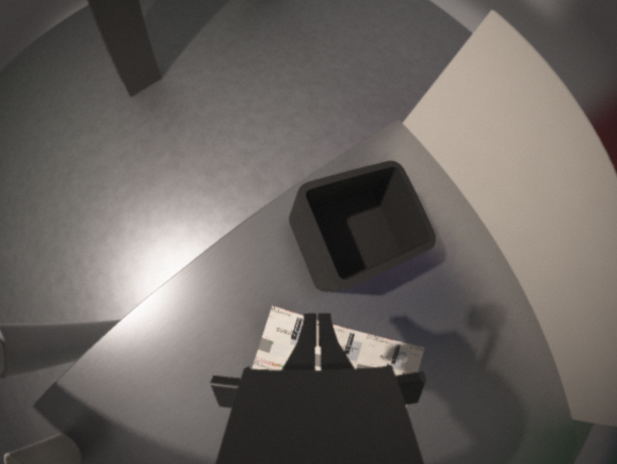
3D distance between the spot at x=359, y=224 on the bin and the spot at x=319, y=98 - 144 centimetres
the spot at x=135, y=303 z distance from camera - 100 centimetres
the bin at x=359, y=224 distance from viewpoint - 33 centimetres
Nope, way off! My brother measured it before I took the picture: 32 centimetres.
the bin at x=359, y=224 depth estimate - 32 centimetres
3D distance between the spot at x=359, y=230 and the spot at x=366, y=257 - 3 centimetres
